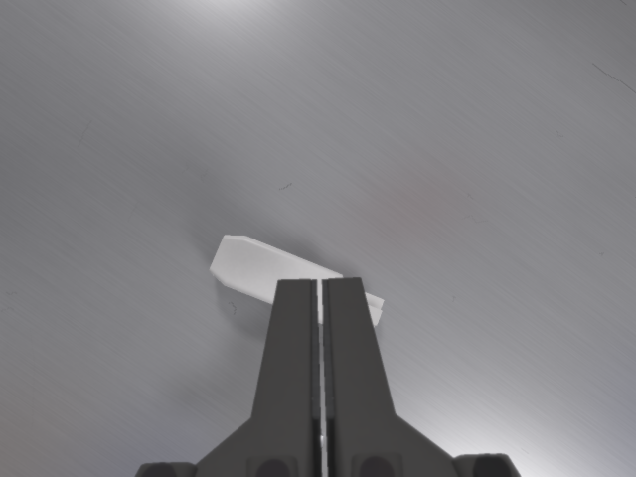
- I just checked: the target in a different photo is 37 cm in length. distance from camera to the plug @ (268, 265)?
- ~12 cm
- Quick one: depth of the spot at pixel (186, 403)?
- ~13 cm
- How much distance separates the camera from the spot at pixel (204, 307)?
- ~13 cm
